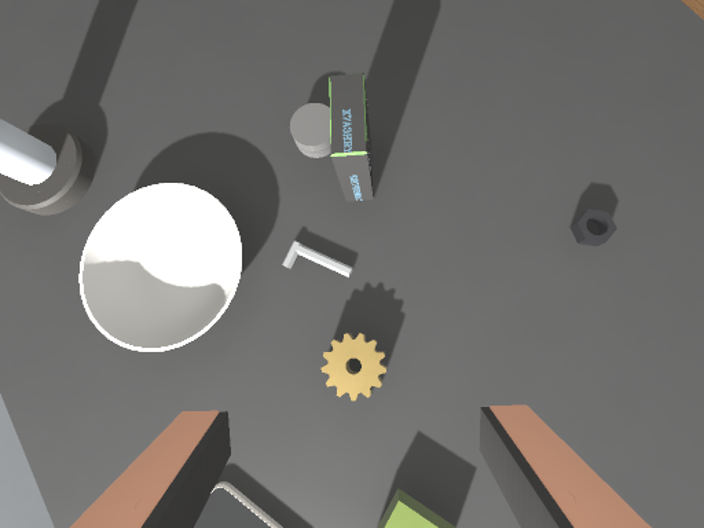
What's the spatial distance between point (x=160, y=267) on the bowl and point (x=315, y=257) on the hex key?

Roughly 14.4cm.

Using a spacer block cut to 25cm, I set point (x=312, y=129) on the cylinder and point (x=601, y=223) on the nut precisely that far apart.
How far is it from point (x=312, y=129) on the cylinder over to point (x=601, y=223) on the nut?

25cm

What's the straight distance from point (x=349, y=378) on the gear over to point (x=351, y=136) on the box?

I get 17.4cm.

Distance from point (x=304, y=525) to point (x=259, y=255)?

I get 21.8cm.

